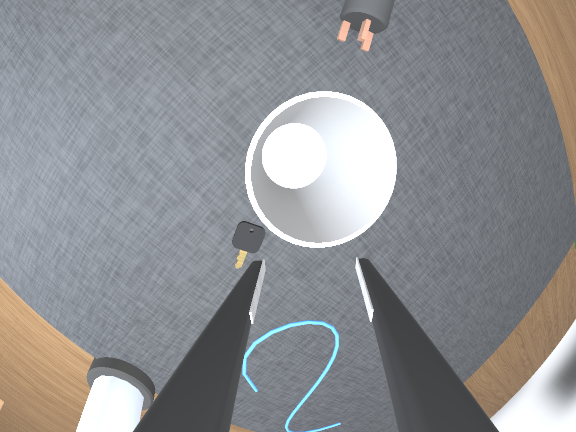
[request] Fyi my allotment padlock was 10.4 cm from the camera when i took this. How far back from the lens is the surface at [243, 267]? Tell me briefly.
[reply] Somewhere near 25.1 cm.
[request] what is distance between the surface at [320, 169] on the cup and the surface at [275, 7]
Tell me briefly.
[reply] Around 14.5 cm, point to point.
